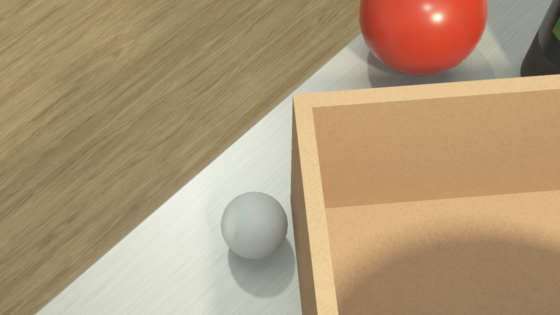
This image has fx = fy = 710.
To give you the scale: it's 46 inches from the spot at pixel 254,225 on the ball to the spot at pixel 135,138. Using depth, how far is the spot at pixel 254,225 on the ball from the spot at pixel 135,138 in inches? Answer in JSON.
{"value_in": 46}

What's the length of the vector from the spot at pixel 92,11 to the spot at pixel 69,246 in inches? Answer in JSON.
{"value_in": 23.8}

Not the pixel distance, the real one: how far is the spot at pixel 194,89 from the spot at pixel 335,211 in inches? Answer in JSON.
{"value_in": 46.6}

